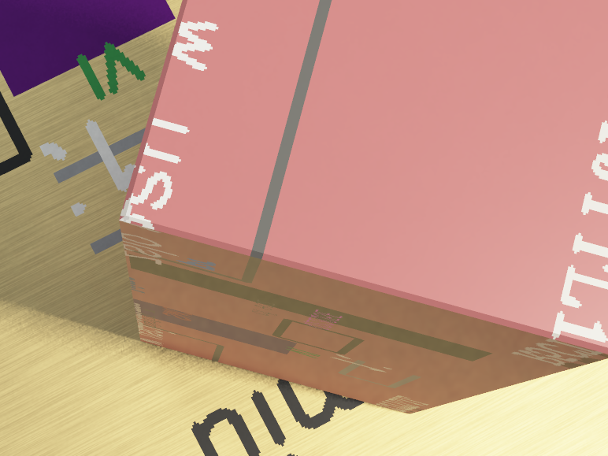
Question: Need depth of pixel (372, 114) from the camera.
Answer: 219 mm

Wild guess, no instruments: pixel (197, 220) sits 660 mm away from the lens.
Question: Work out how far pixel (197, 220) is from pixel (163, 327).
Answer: 134 mm

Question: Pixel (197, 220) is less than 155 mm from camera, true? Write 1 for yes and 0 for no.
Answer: 0

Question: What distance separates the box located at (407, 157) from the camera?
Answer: 219 mm

